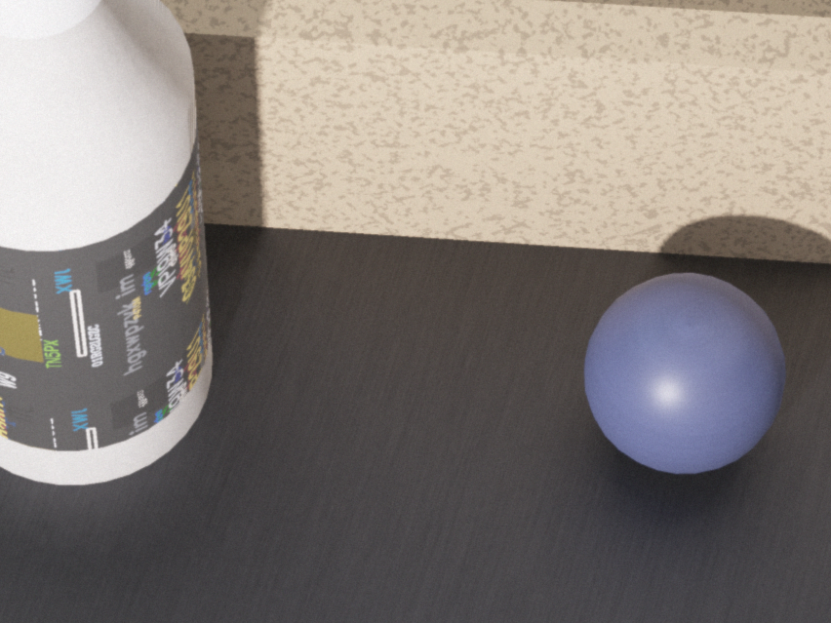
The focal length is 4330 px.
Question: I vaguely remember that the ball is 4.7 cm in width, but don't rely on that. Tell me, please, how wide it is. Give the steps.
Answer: Distance ≈ 91.5 cm
Opposite edges: (590, 404), (778, 342)
Apparent span = sqrt((778 - 590)^2 + (404 - 342)^2) = 198 px
Actual span = distance * apparent span / focal length = 91.5 * 198 / 4330 = 4.2 cm
